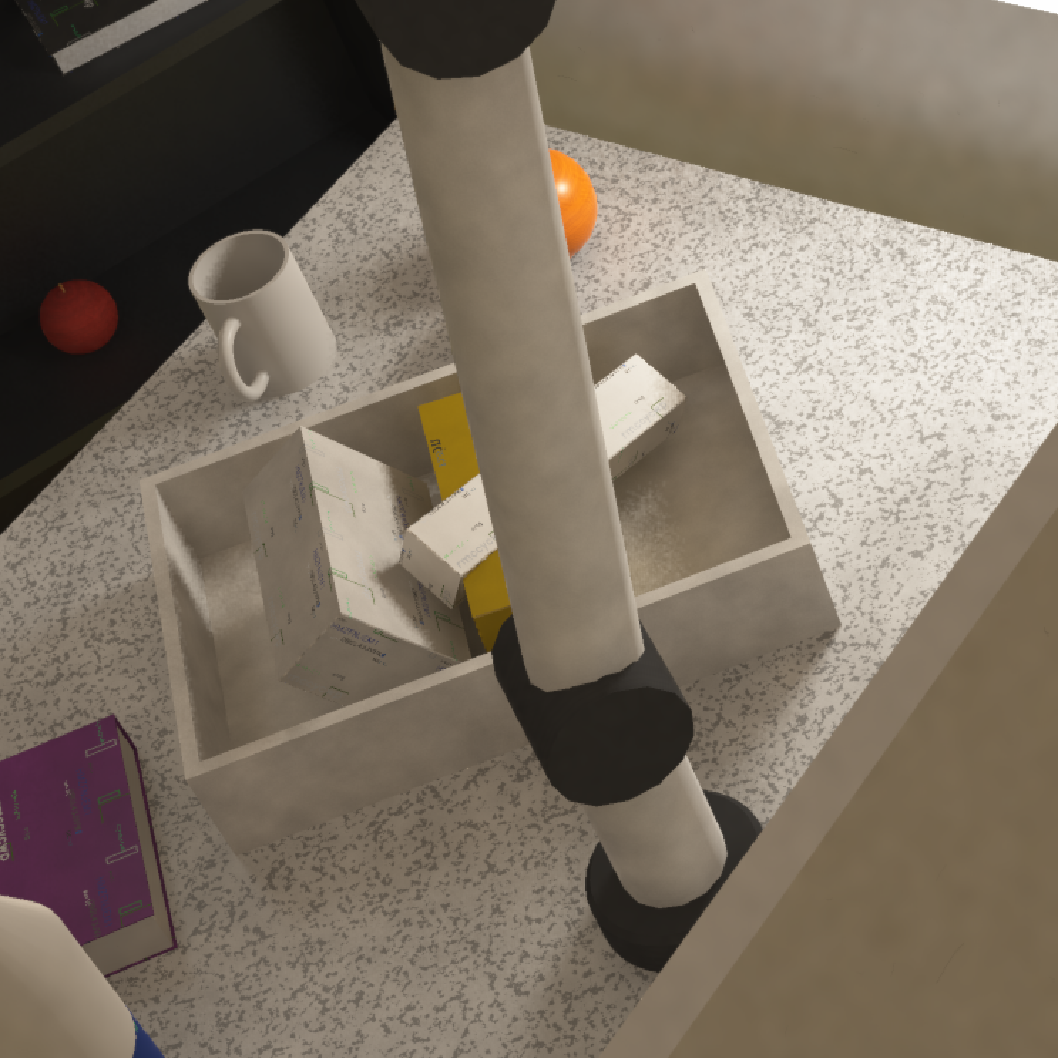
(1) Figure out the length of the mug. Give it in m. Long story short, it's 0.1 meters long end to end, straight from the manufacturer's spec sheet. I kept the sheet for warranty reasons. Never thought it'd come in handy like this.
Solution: 0.1 meters.
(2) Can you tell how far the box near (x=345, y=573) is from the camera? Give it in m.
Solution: 1.5 meters.
